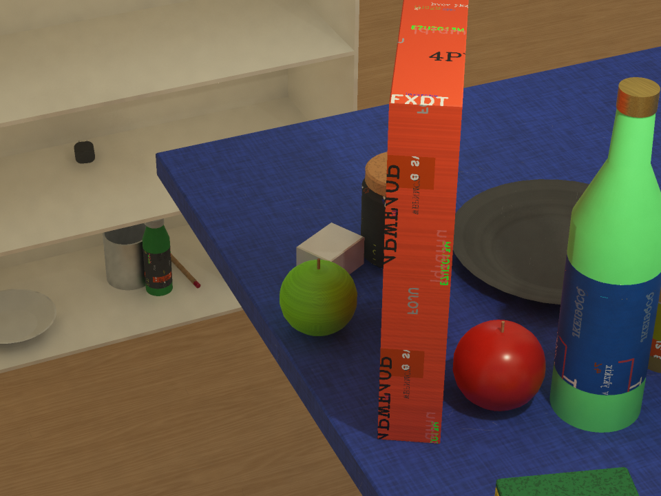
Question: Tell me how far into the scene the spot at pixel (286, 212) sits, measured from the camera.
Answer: 60.1 inches

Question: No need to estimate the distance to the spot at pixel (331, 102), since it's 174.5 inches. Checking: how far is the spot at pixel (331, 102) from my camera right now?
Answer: 174.5 inches

